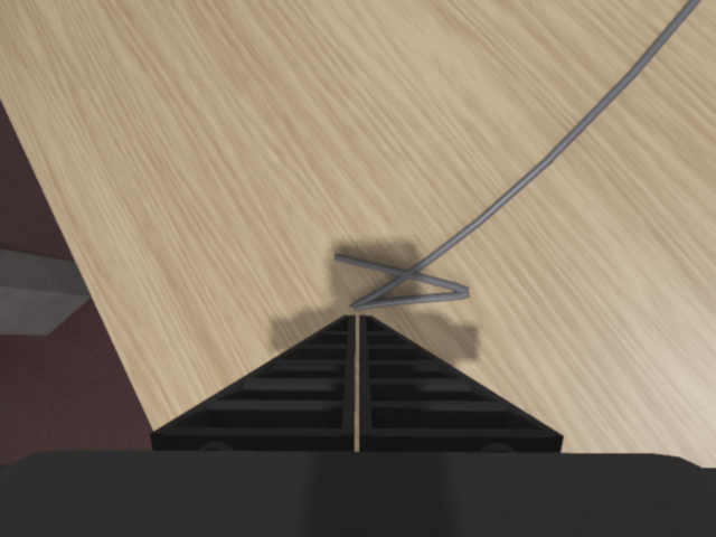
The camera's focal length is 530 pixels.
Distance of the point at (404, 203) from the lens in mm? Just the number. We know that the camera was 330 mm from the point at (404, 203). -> 330
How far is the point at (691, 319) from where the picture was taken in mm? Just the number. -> 268
